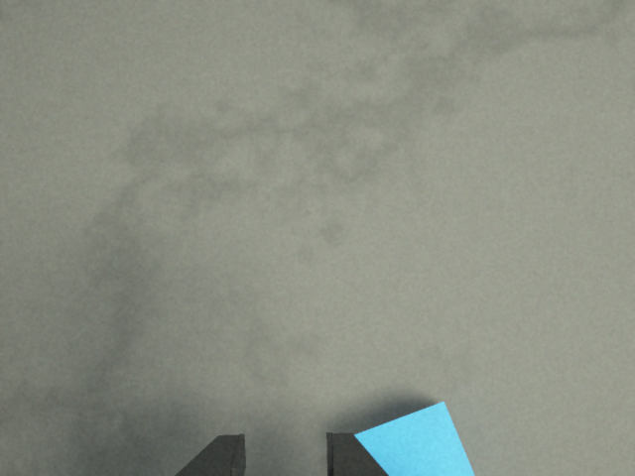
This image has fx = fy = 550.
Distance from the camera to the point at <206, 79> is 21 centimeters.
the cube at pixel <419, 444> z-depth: 13 centimeters
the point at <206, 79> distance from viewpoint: 21 centimeters
